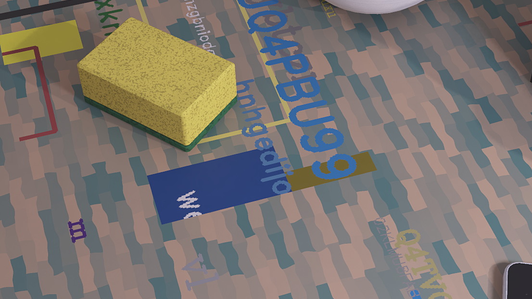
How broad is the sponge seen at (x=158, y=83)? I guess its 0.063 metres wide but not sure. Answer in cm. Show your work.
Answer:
Distance ≈ 75.1 cm
Opposite edges: (135, 126), (179, 38)
Apparent size = √((179 - 135)² + (126 - 38)²) = 98 px
Focal length ≈ 1050 px
True size = distance × apparent size / focal length = 75.1 × 98 / 1050 = 7.0 cm
